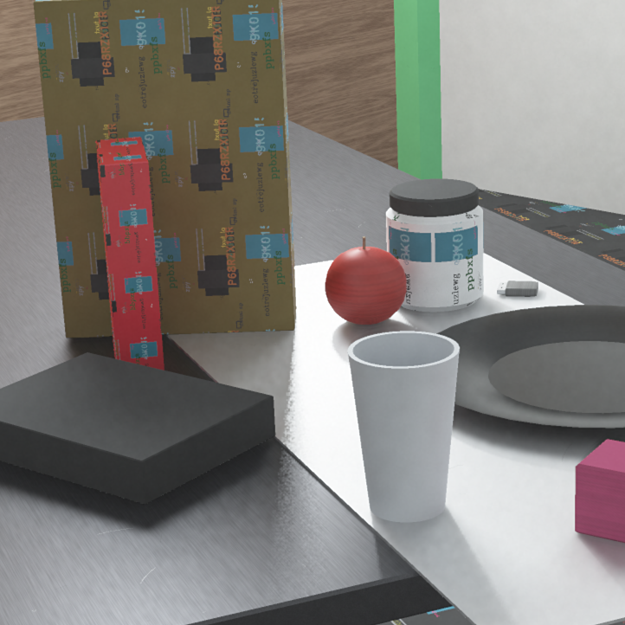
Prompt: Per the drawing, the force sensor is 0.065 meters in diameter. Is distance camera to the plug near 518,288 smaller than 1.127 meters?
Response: No

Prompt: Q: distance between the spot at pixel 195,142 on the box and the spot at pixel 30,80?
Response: Estimated: 2.964 meters.

